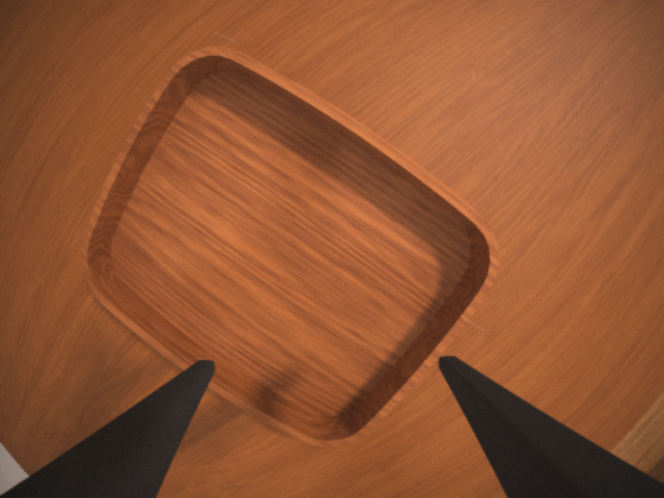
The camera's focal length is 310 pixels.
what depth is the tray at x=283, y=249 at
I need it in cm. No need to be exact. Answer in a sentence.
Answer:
The distance from the camera to the tray at x=283, y=249 is 20 cm.
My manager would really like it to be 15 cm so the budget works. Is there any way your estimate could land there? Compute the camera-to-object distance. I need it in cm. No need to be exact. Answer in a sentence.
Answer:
Along the camera's viewing axis, the tray at x=283, y=249 is 20 cm out.
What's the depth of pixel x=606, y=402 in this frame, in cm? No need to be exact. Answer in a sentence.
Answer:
Relative to the camera, pixel x=606, y=402 sits at a depth of 22 cm.
